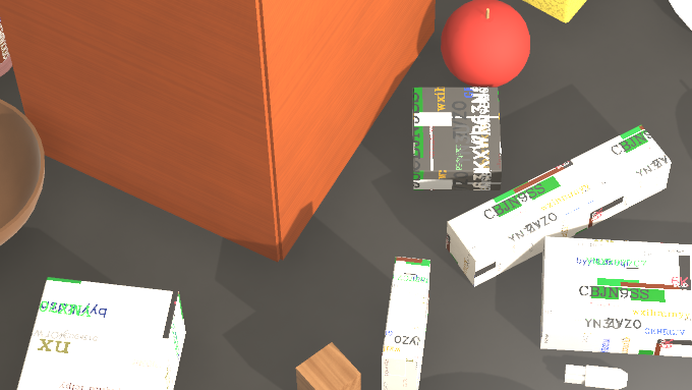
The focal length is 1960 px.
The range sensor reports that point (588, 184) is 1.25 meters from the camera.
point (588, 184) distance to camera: 1.25 meters.
